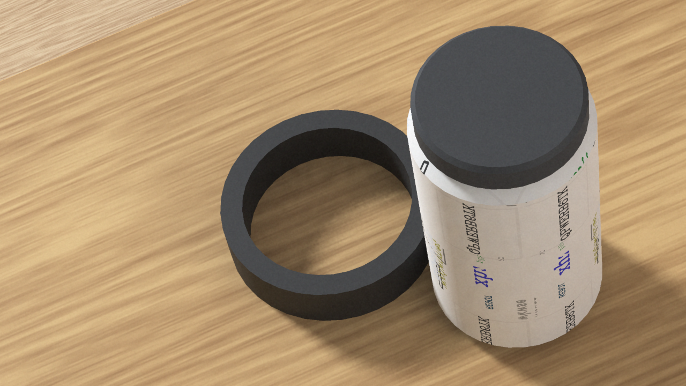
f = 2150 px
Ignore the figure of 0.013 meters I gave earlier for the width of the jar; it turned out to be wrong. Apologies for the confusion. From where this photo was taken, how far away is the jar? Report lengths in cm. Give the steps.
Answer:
Actual size ~ 7.3 cm
Opposite edges: (416, 189), (599, 183)
Size in pixels = sqrt((599 - 416)**2 + (189 - 183)**2) = 183 px
Depth = focal length * actual size / size in pixels = 2150 * 7.3 / 183 = 85.8 cm
